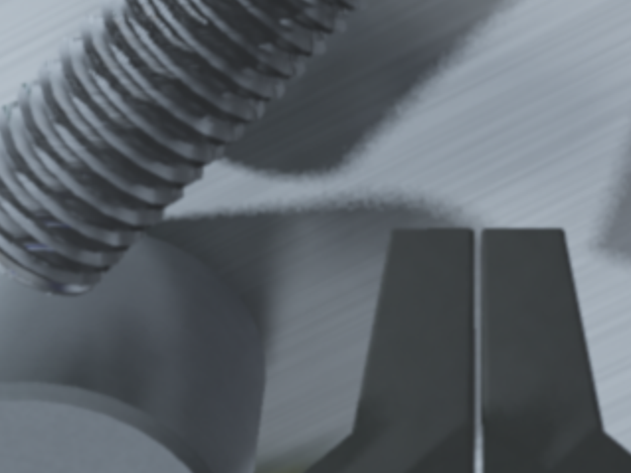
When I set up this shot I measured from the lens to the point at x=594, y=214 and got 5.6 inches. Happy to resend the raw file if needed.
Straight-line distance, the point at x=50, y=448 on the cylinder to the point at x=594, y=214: 2.7 inches.
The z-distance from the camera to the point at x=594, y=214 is 5.6 inches.
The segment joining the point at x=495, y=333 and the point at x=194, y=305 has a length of 1.8 inches.
